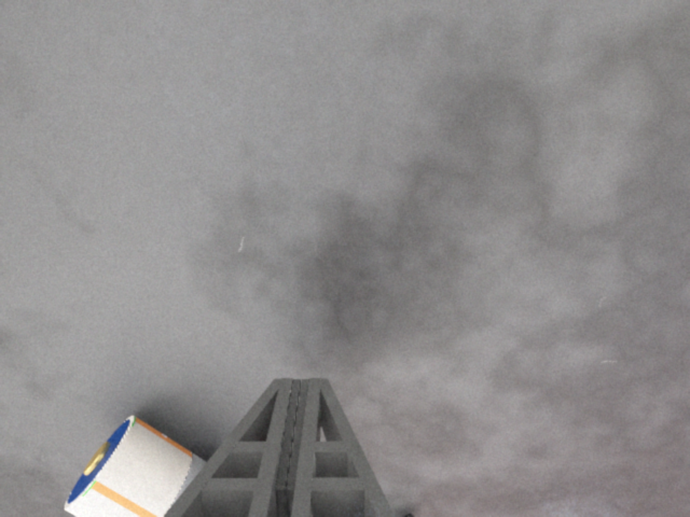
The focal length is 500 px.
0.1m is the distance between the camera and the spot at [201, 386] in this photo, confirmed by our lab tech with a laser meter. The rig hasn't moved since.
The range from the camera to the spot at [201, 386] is 0.1m.
